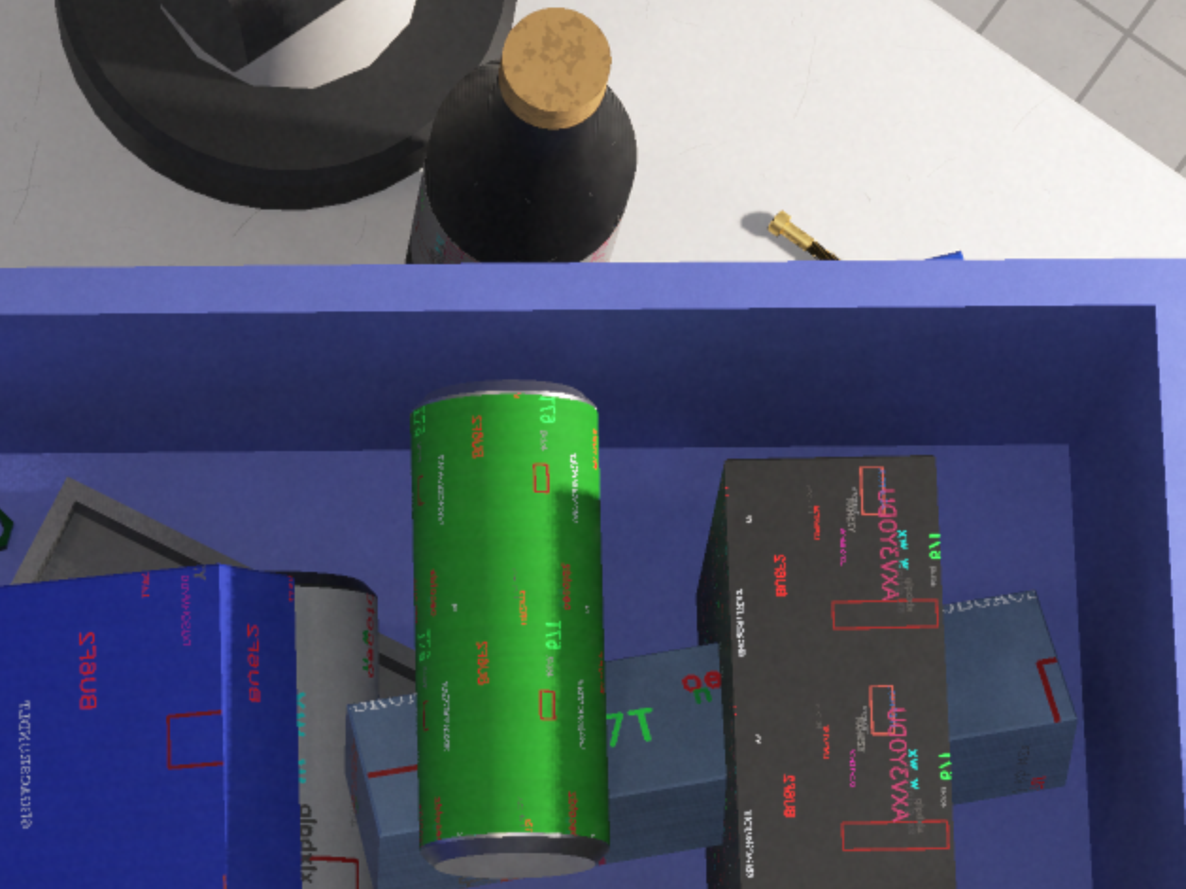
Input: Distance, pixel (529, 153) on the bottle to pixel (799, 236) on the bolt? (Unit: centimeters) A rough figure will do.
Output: 21
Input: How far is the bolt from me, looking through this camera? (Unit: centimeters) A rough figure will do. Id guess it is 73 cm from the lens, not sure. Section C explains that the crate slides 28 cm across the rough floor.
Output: 208
